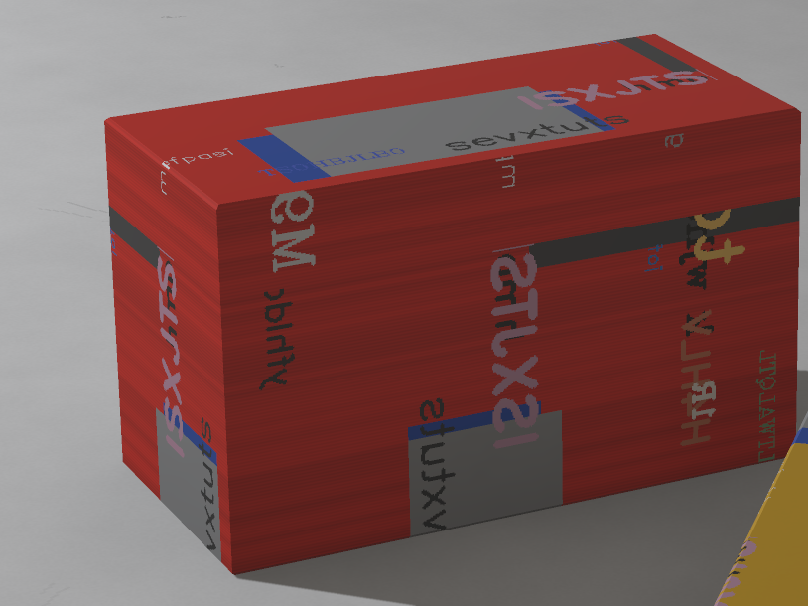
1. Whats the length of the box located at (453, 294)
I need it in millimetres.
~137 mm.
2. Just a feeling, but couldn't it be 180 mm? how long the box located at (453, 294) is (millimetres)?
~137 mm.
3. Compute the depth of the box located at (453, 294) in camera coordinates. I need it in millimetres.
~672 mm.
